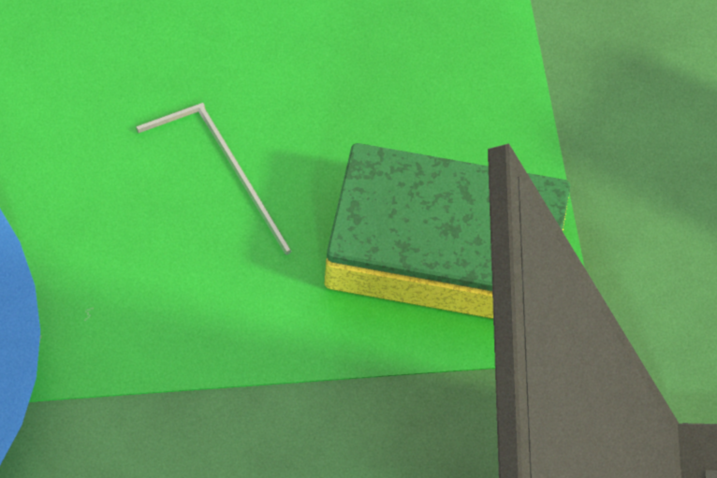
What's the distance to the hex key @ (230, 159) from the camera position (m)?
1.4 metres.
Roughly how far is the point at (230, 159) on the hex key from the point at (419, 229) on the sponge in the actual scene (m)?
0.09 metres.
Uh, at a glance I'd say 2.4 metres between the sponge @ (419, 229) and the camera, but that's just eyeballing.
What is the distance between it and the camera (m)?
1.36 metres.
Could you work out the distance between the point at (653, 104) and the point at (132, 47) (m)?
0.22 metres.
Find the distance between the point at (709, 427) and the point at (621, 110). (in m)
0.17 metres.
